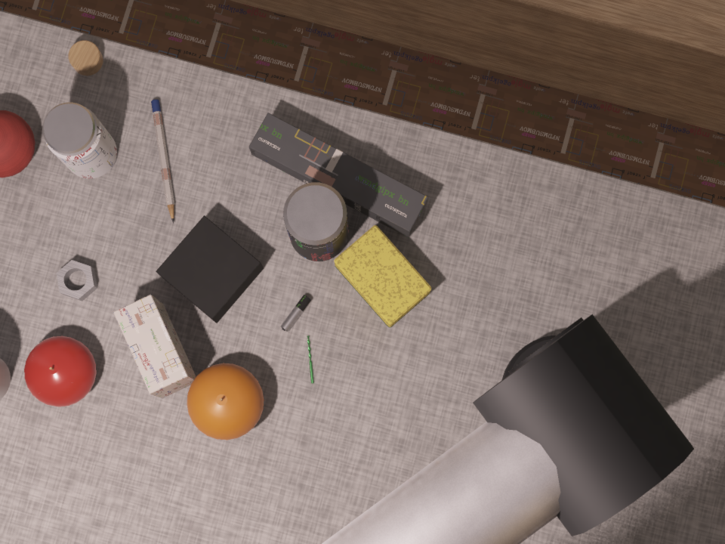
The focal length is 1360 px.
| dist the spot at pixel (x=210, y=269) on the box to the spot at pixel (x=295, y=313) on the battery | 10.7 cm |
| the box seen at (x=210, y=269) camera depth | 147.3 cm |
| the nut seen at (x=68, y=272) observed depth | 150.4 cm |
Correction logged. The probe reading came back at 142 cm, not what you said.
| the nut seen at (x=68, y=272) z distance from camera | 142 cm |
